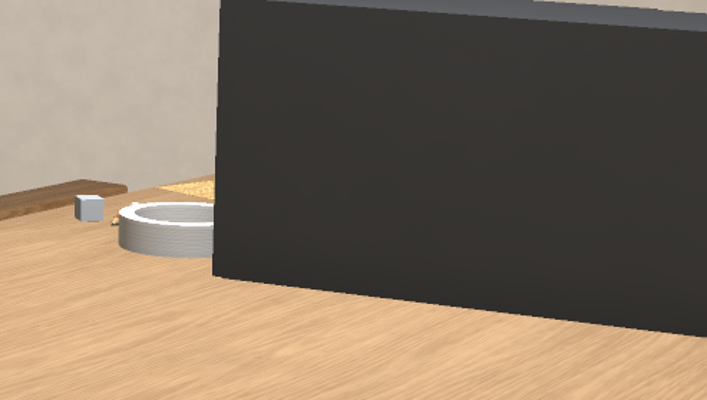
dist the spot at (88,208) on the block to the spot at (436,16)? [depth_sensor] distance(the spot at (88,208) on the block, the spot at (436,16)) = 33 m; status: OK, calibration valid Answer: Roughly 0.394 m. The 33 m figure must have the wrong number or unit.
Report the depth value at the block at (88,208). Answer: That's 1.484 m.
